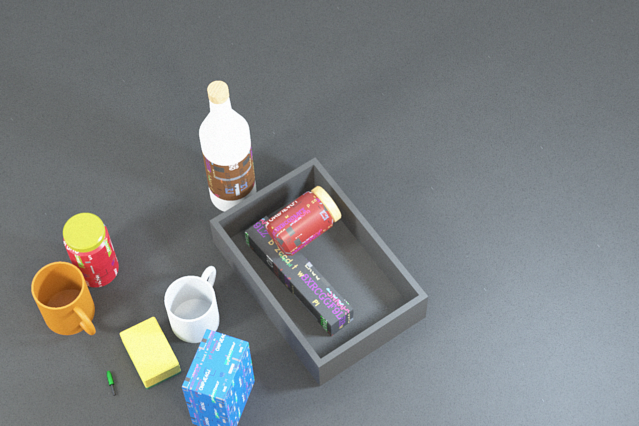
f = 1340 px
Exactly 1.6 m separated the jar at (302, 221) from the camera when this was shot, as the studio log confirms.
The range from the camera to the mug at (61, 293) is 1.65 m.
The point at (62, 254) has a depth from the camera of 1.68 m.
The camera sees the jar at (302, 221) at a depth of 1.6 m.
